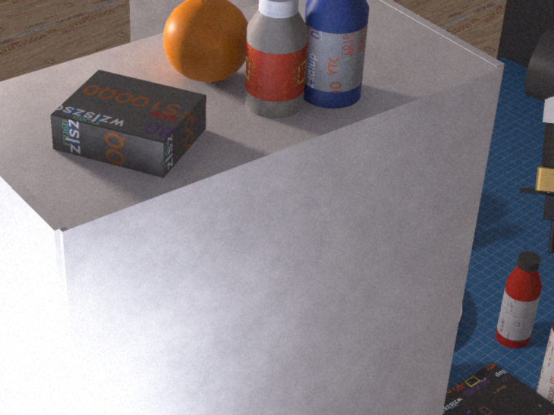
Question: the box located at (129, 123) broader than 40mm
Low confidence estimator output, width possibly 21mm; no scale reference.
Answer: Yes.

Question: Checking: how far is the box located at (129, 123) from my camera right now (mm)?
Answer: Somewhere near 905mm.

